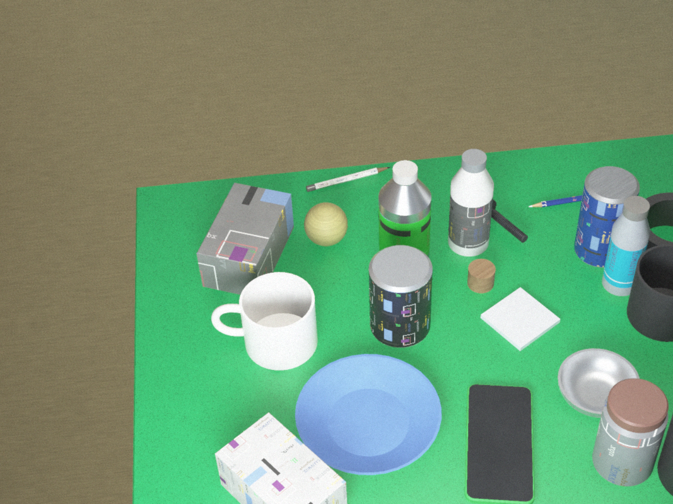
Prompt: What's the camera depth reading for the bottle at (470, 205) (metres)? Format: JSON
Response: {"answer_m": 1.44}

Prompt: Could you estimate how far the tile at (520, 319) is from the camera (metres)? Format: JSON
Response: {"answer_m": 1.42}

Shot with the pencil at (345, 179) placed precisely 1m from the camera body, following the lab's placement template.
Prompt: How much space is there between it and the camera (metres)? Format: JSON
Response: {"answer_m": 1}

